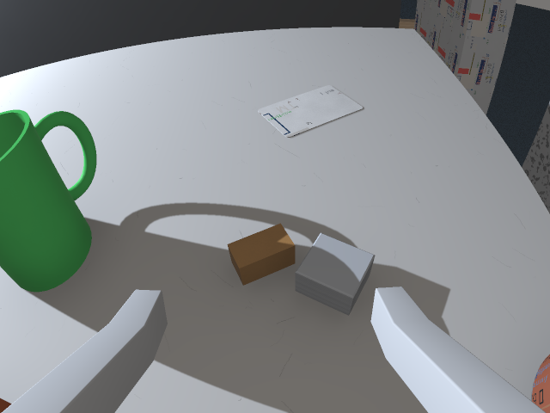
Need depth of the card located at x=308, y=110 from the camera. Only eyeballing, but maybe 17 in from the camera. About 13.3 in from the camera.
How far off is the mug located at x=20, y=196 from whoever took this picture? Estimated at 6.8 in.
